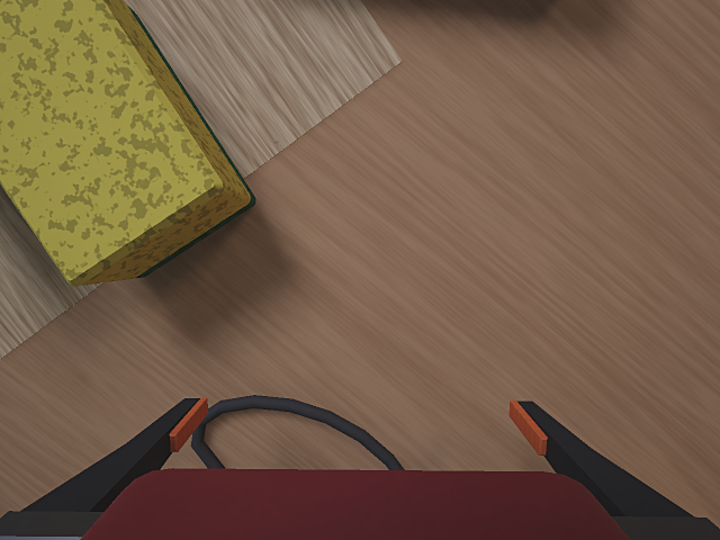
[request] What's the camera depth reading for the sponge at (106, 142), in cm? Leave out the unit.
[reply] 11
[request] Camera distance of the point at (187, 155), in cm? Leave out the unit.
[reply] 11
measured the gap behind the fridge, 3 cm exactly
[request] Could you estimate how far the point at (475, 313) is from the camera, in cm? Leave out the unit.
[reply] 15
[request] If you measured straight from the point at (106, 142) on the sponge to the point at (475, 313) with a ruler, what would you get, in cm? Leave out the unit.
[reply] 14
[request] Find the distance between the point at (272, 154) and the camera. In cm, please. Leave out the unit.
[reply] 15
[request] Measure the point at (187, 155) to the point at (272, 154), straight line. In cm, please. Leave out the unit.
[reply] 4
